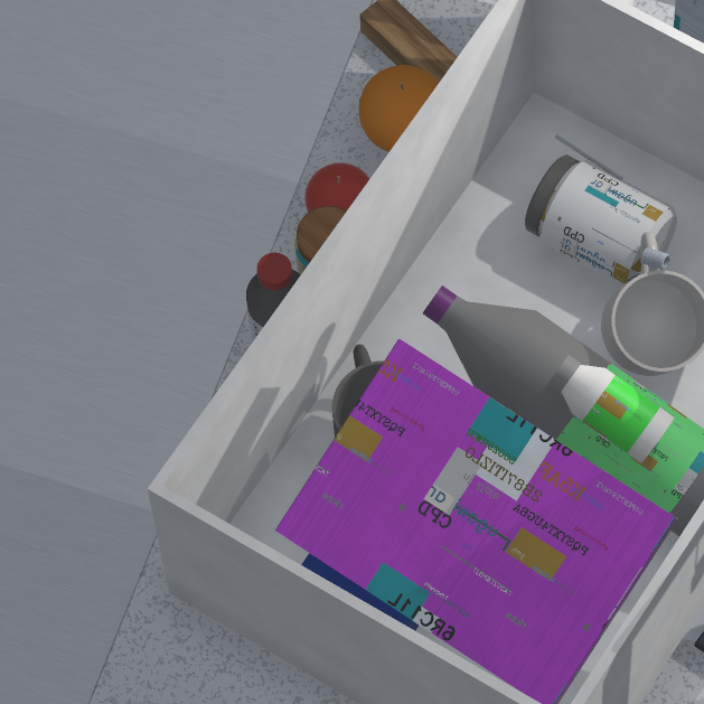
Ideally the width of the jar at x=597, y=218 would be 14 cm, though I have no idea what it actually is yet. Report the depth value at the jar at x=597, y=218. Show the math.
Actual span: about 10.4 cm
Opposite edges: (538, 187), (639, 242)
Span in the image = sqrt((639 - 538)^2 + (242 - 187)^2) = 115 px
Focal length: about 3820 px
Distance from the camera = focal length * actual span / span in the image = 3820 * 10.4 / 115 = 345.5 cm
